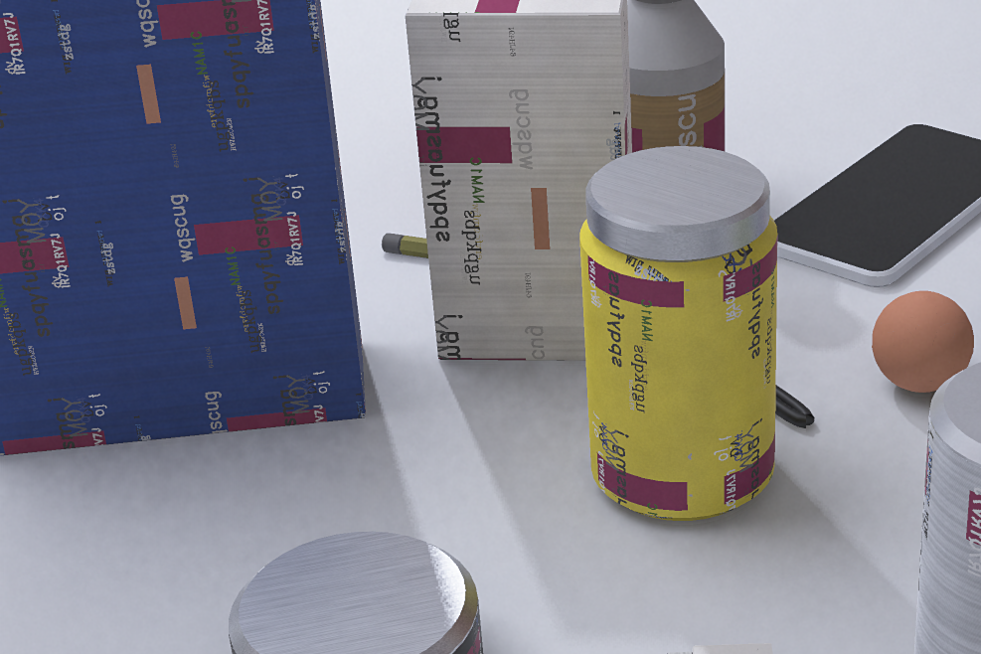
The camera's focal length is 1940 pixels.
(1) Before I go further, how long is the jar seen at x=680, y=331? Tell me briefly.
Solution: Looks like 14.2 centimeters.
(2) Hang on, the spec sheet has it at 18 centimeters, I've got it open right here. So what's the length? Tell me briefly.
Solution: You said it's 18 centimeters.
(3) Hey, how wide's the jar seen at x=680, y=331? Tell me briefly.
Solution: 9 centimeters
